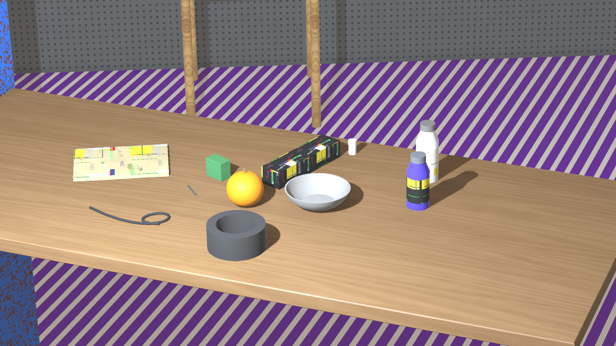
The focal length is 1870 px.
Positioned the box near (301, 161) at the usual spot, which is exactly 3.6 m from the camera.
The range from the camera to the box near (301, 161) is 3.6 m.
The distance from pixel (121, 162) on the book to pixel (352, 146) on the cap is 0.46 m.
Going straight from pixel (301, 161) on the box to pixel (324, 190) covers 0.09 m.
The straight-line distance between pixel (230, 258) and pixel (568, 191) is 0.68 m.
